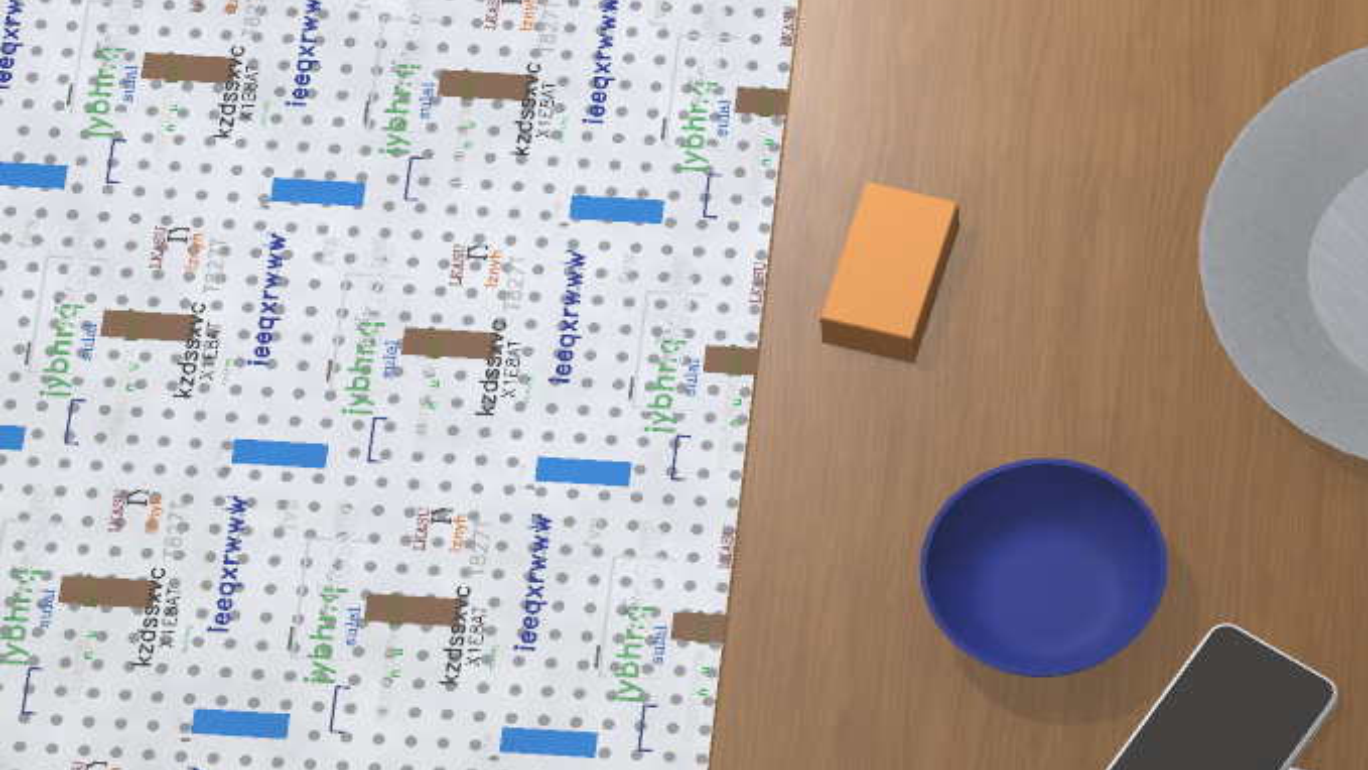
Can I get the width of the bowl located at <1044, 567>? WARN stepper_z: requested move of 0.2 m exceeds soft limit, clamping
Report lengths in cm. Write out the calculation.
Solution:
Distance ≈ 479.8 cm
Opposite edges: (935, 621), (1152, 513)
Size in pixels = √((1152 − 935)² + (621 − 513)²) = 242 px
Focal length ≈ 9910 px
Physical size = distance × size in pixels / focal length = 479.8 × 242 / 9910 = 11.7 cm
